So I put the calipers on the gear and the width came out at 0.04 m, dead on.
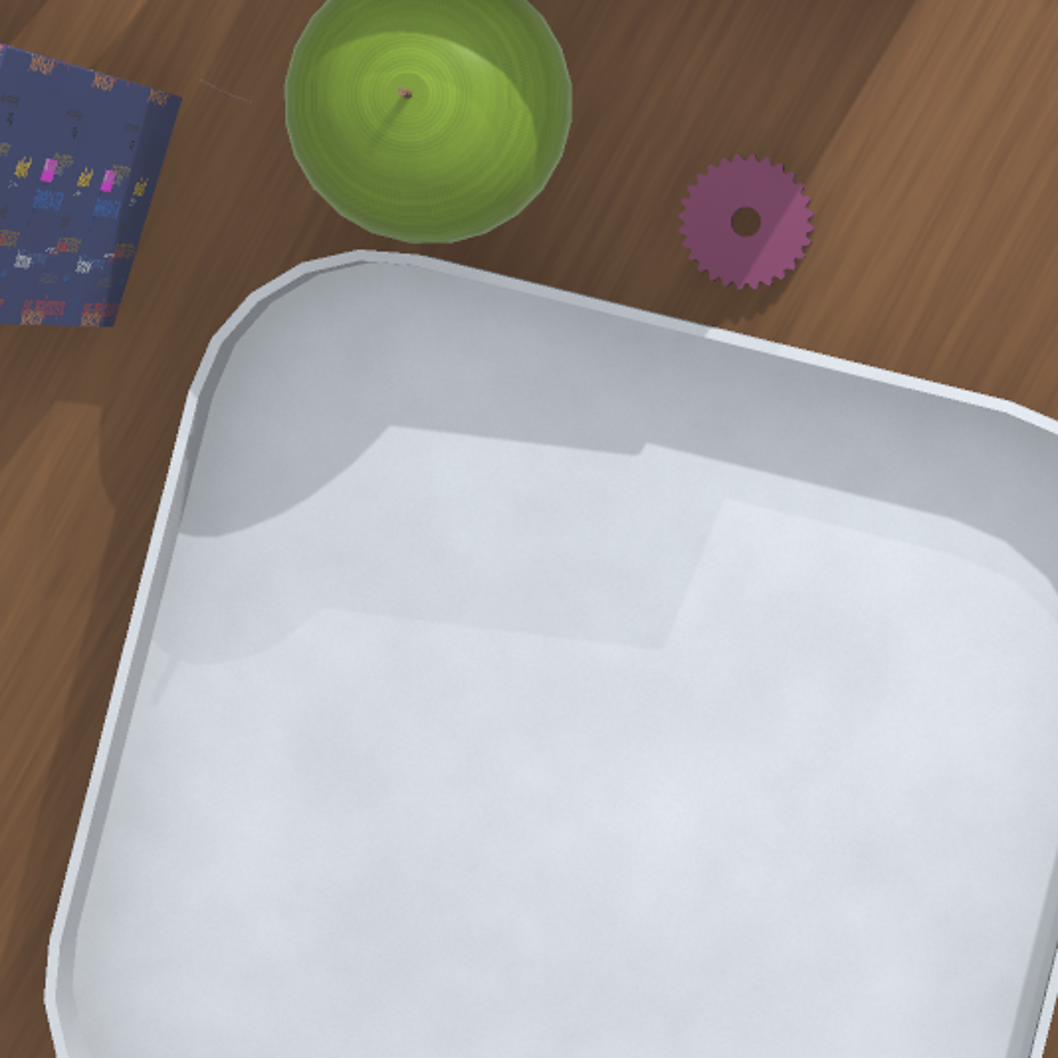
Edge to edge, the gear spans 0.04 m.
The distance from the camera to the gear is 1.39 m.
